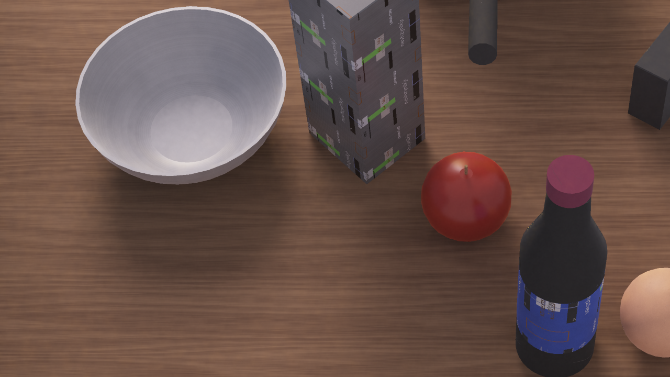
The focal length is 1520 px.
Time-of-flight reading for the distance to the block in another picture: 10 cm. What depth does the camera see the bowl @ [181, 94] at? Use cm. ~131.7 cm.
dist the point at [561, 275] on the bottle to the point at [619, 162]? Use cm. ~25.1 cm.
